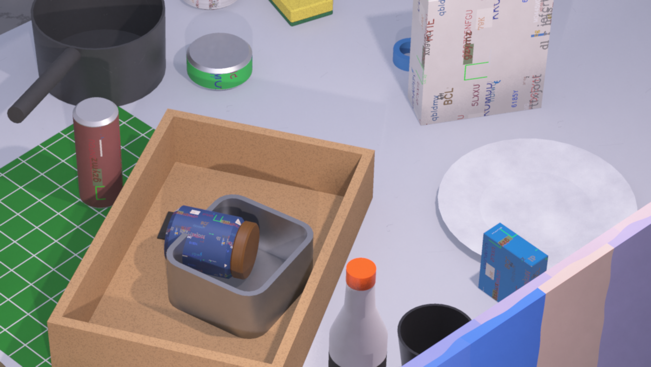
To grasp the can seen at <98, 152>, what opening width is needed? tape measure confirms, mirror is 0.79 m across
0.05 m
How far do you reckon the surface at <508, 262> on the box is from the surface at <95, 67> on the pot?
0.6 m
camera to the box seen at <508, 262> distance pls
2.2 m
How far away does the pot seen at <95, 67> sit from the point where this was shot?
2.45 m
